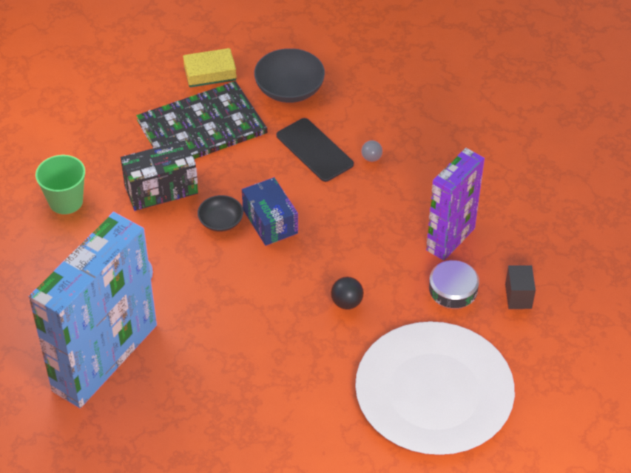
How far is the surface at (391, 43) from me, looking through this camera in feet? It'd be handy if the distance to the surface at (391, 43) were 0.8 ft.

~9.6 ft

